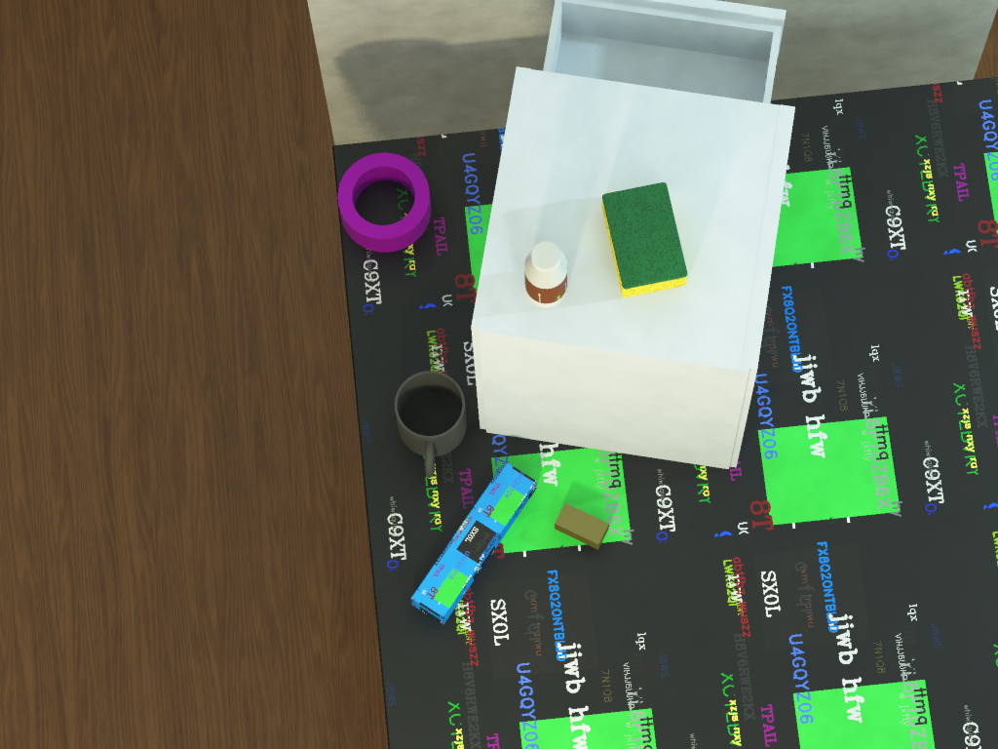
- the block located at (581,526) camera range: 11.7ft
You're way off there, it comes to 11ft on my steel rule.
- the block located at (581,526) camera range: 11ft
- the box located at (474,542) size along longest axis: 0.6ft
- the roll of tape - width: 0.3ft
